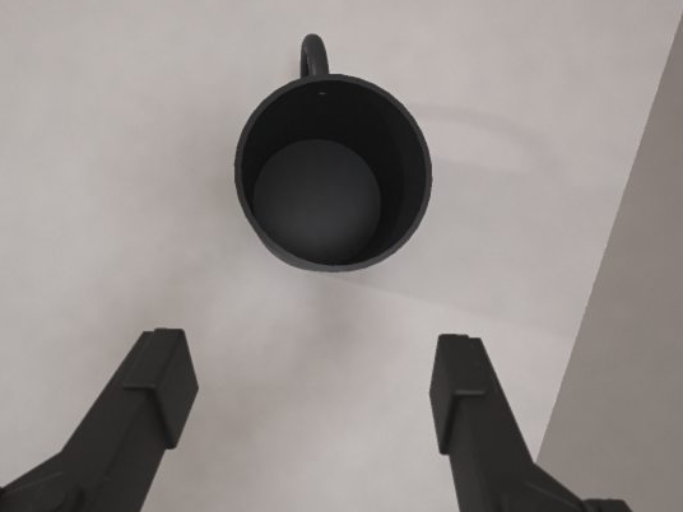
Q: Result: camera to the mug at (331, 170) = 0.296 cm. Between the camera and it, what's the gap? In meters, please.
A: About 0.296m, going by the photo. Is 0.296 cm a typo?
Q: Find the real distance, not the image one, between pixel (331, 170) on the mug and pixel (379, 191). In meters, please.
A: 0.035m
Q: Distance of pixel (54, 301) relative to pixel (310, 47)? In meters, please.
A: 0.215m
